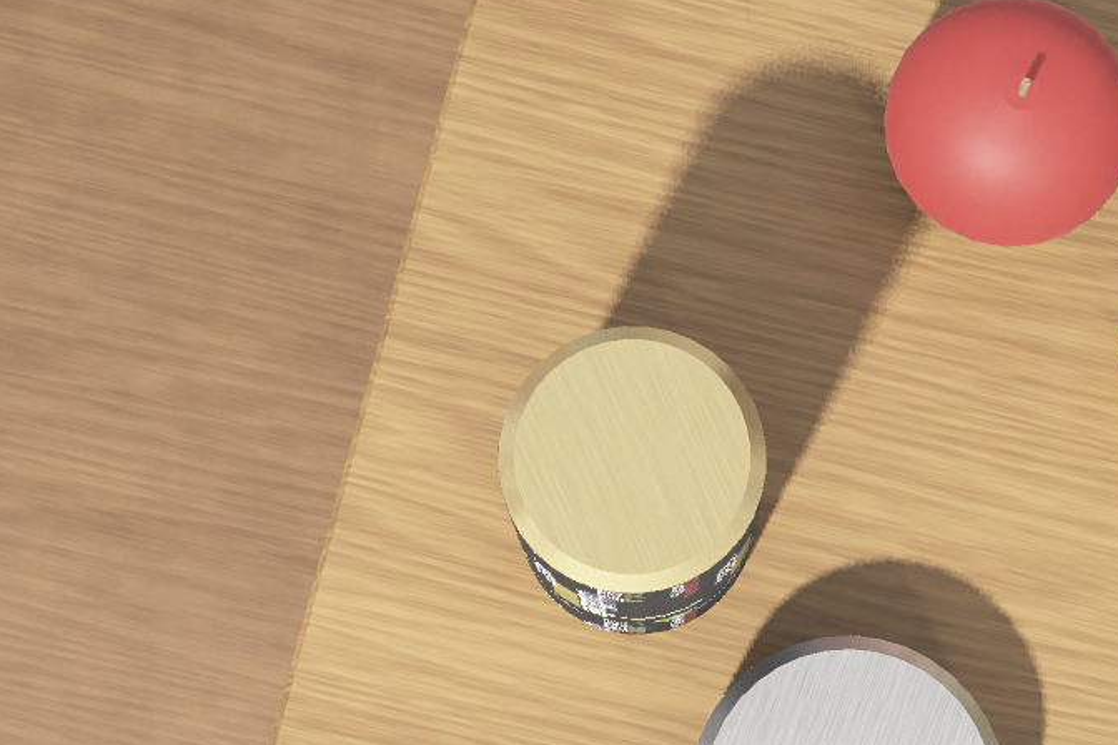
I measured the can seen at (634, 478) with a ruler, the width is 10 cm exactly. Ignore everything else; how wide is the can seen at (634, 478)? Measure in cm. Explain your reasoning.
True size = 10.0 cm (as stated)
Answer: 10.0 cm
